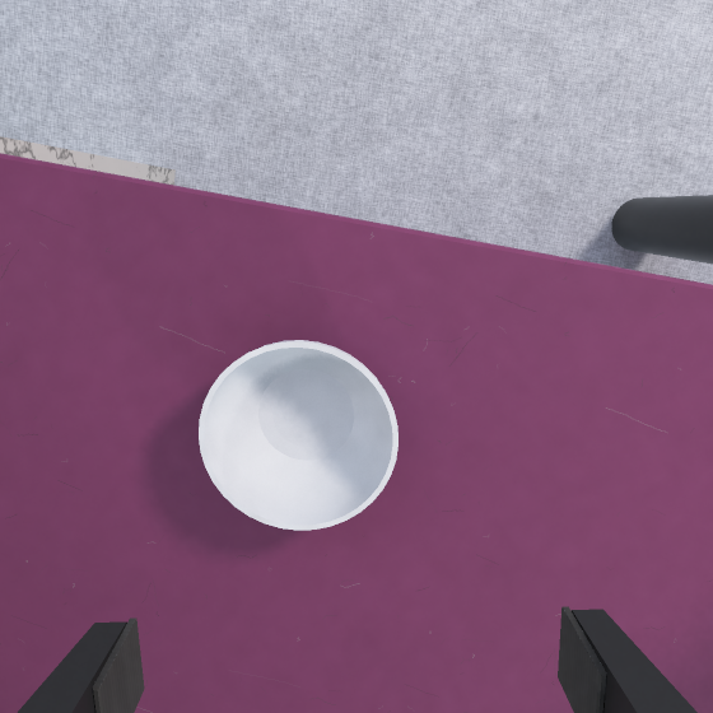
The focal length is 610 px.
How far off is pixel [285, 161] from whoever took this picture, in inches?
41.3 inches
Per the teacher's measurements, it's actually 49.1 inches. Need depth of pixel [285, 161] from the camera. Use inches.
49.1 inches
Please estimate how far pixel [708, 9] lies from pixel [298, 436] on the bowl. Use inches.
48.9 inches
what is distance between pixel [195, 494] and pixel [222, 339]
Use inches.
4.7 inches
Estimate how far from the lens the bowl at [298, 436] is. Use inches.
16.9 inches
